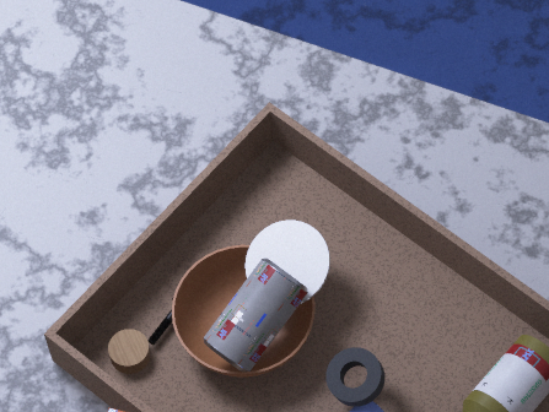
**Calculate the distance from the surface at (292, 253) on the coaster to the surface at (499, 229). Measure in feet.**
0.9 feet.

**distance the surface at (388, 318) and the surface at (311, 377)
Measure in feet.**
0.4 feet.

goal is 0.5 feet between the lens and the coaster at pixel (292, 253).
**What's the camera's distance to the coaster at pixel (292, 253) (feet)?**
9.1 feet.

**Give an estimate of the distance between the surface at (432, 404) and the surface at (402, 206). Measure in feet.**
0.8 feet.

